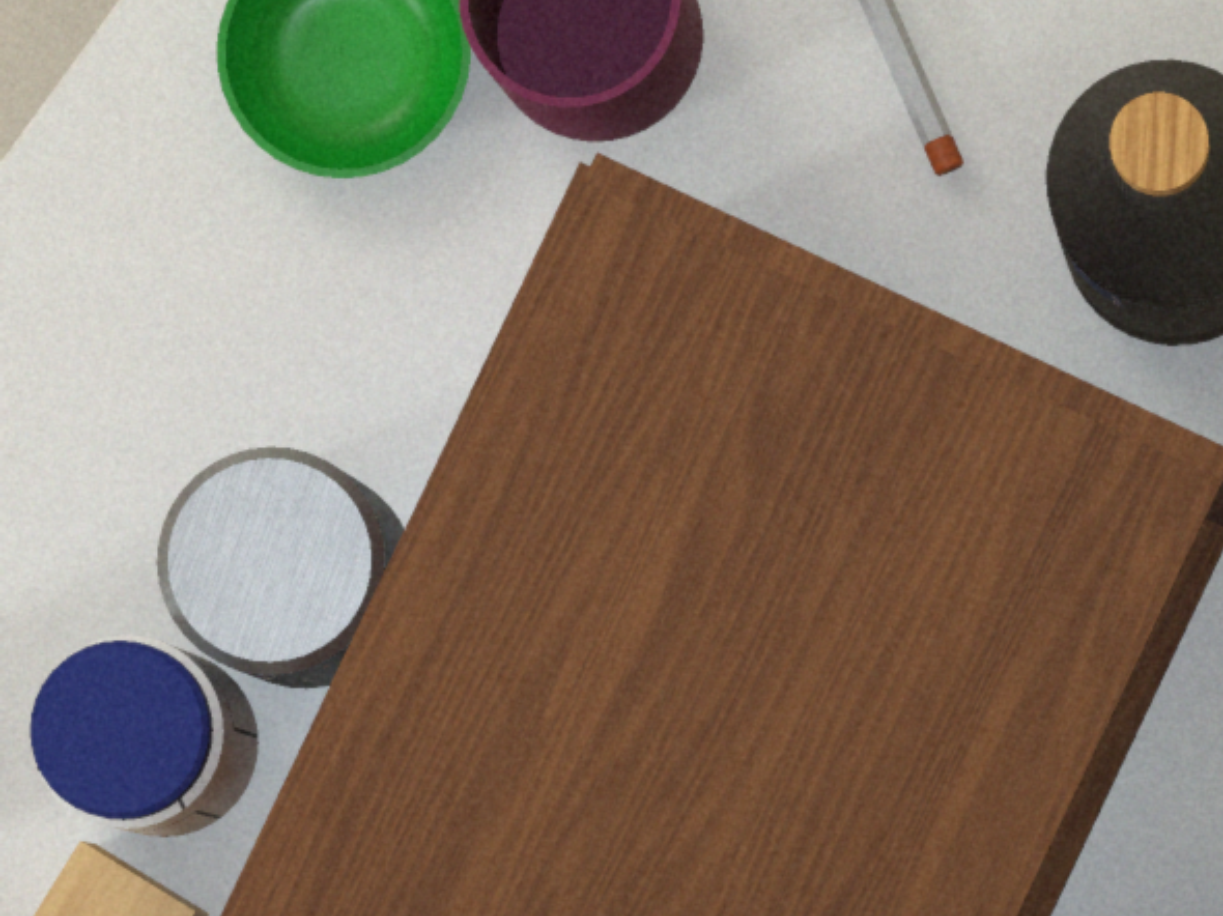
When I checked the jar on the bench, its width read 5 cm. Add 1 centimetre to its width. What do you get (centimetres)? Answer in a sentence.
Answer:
That would be 6 centimetres.
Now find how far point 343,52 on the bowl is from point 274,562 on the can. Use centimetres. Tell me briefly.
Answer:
Straight line: 17 centimetres.
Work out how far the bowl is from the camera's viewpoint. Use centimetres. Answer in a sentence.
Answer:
The depth is 254 centimetres.
